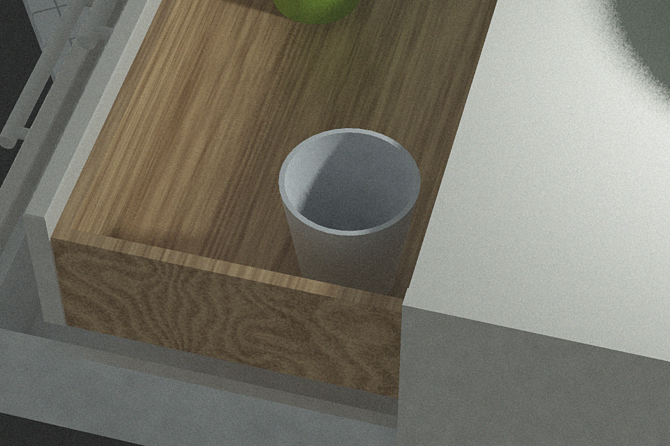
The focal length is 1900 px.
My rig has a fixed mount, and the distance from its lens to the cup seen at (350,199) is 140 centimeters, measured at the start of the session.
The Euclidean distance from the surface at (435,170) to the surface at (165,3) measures 24.4 centimeters.
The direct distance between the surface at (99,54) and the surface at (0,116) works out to 185.6 centimeters.
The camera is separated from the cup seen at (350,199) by 140 centimeters.
